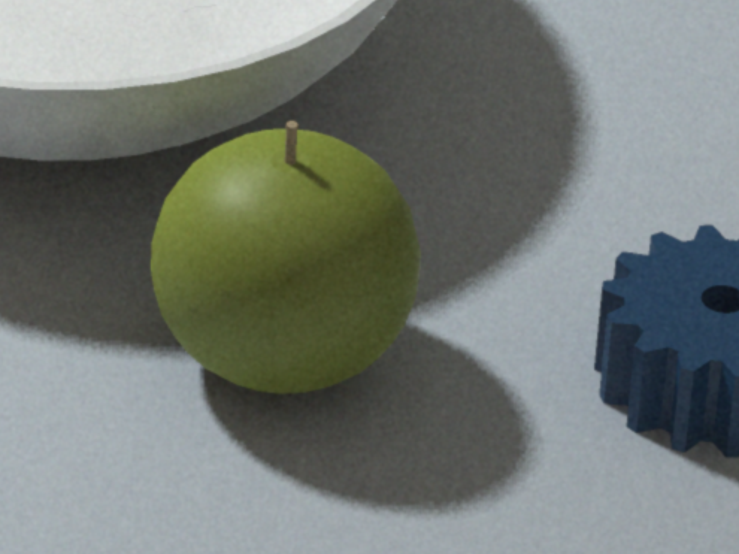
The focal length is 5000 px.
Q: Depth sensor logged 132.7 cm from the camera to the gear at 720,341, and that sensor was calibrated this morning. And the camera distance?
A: 132.7 cm
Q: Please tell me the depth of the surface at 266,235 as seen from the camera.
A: Approx. 130.2 cm
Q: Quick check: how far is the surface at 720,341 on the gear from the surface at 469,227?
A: Approx. 10.7 cm
